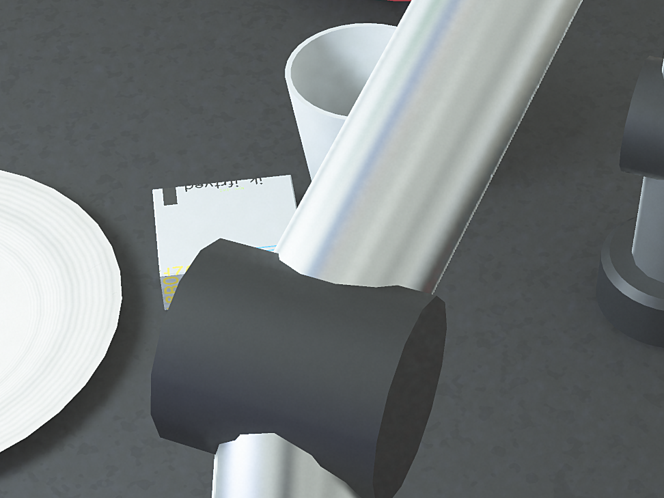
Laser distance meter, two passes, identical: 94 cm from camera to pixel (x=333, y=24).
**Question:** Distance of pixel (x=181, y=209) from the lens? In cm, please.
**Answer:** About 78.4 centimeters.

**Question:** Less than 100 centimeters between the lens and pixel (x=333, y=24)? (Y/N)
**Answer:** Y.

